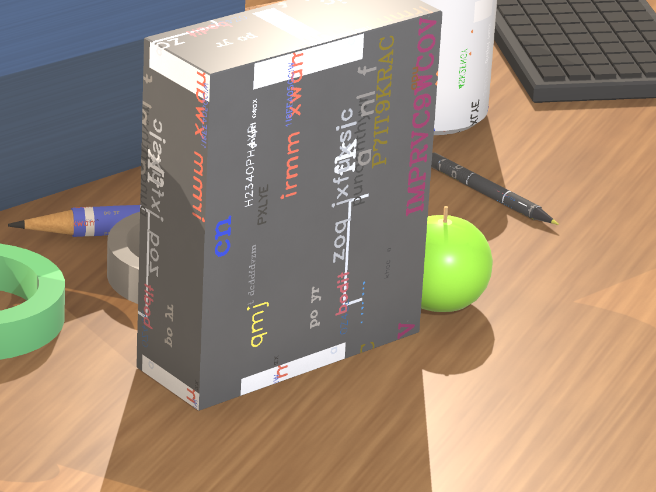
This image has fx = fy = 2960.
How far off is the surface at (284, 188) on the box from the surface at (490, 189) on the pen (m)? I'd say 0.3 meters.
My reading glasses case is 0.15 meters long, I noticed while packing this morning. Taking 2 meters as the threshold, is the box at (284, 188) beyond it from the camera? no
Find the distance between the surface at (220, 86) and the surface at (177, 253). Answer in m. About 0.1 meters.
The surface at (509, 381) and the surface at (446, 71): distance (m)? 0.3 meters or so.
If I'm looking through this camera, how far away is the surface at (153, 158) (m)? Approximately 1.7 meters.
